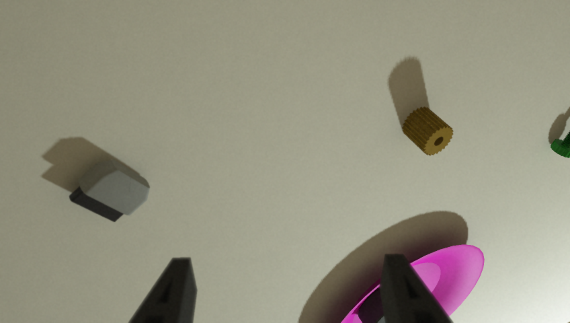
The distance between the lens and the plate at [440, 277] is 51 centimetres.
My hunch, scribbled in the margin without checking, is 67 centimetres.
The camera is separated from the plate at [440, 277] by 51 centimetres.
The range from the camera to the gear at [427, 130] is 32 centimetres.
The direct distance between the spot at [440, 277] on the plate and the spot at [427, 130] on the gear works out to 25 centimetres.
